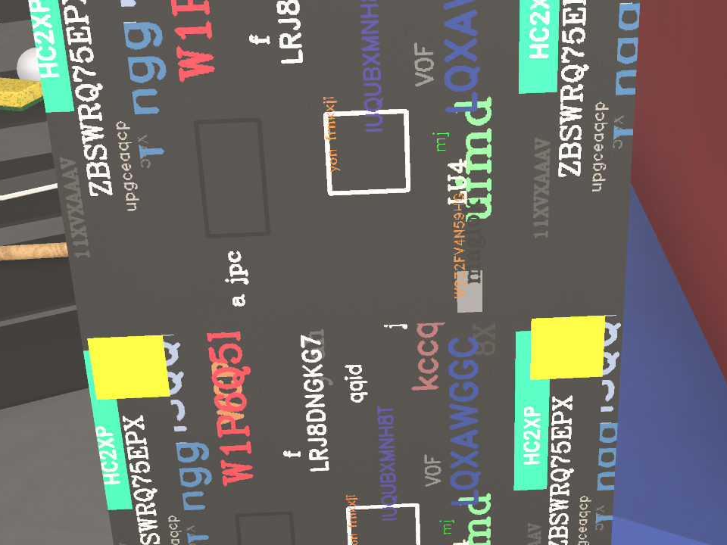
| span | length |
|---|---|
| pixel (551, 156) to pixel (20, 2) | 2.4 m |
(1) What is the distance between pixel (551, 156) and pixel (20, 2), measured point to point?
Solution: 2.4 m.
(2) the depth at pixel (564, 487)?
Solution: 0.297 m.
